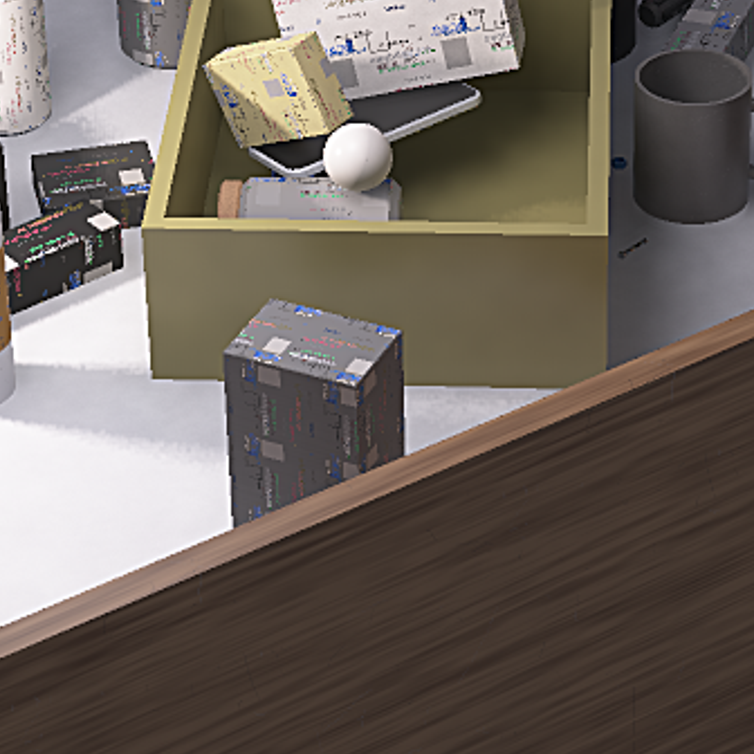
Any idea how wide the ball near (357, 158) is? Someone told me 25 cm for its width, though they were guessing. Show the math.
Depth ≈ 238.0 cm
Opposite edges: (324, 157), (391, 157)
Span in pixels = 391 − 324 = 67 px
Focal length ≈ 3510 px
Actual span = depth × span in pixels ÷ focal length = 238.0 × 67 ÷ 3510 = 4.5 cm
